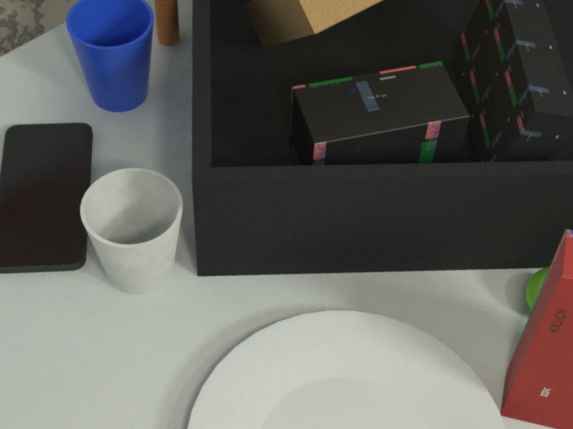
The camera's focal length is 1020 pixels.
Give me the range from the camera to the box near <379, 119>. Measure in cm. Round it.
83 centimeters
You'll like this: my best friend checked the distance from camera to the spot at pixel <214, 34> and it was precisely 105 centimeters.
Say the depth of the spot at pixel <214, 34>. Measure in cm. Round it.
105 centimeters
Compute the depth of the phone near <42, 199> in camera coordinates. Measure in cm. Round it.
90 centimeters
